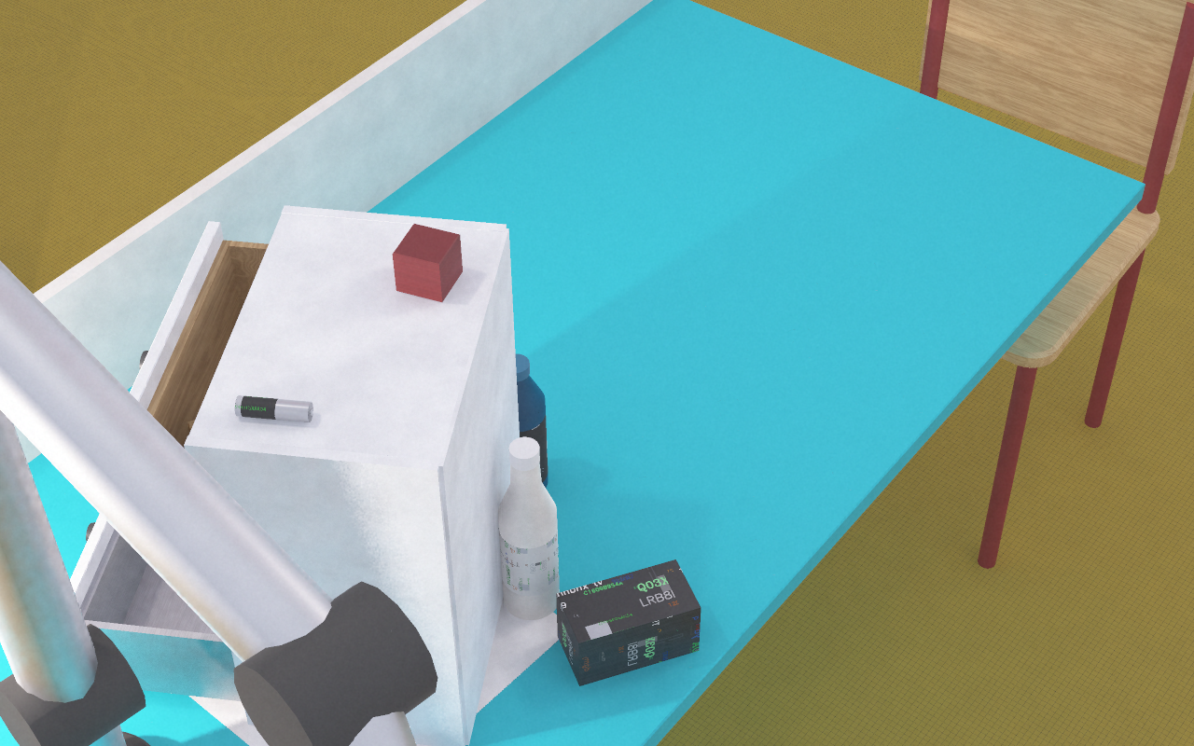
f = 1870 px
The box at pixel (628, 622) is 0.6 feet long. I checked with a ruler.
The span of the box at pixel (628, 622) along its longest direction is 0.6 feet.
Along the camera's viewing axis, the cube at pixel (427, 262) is 7 feet out.
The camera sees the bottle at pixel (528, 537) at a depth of 7.7 feet.
